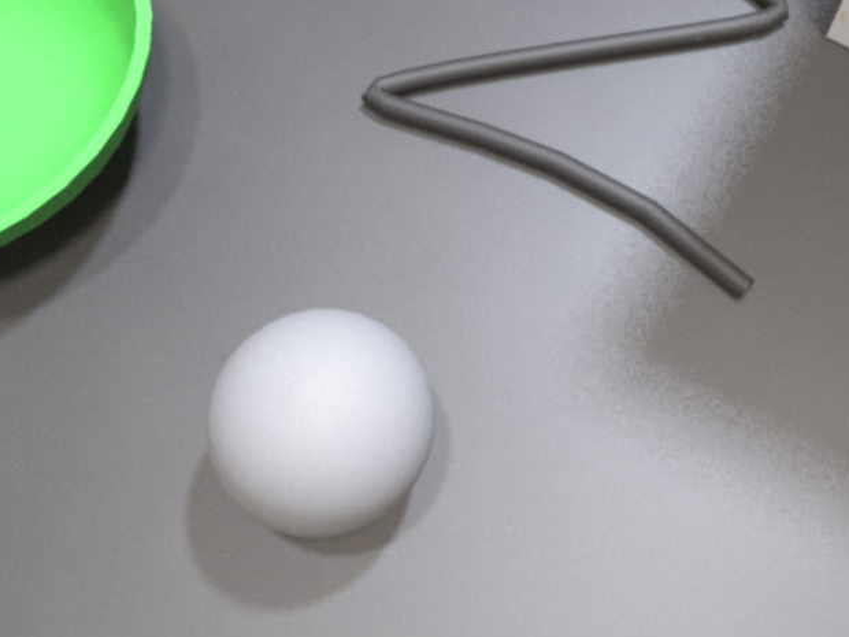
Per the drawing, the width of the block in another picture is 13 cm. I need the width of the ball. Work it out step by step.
Distance ~ 18.5 cm
Endpoints: (219, 372), (420, 473)
Span in pixels = sqrt((420 - 219)**2 + (473 - 372)**2) = 225 px
Focal length ~ 1010 px
Physical span = distance * span in pixels / focal length = 18.5 * 225 / 1010 = 4.1 cm
